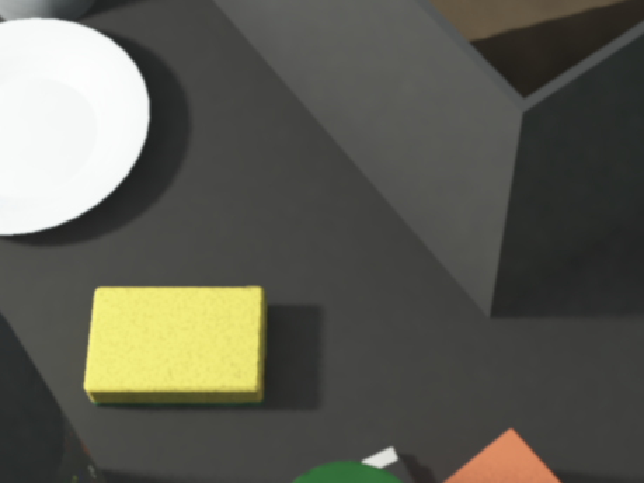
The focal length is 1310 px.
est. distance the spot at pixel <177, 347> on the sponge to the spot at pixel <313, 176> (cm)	14.8
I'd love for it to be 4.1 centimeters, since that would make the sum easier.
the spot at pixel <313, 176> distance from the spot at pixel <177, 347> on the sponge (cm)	14.8
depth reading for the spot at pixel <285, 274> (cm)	78.7
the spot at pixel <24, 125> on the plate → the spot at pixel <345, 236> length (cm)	22
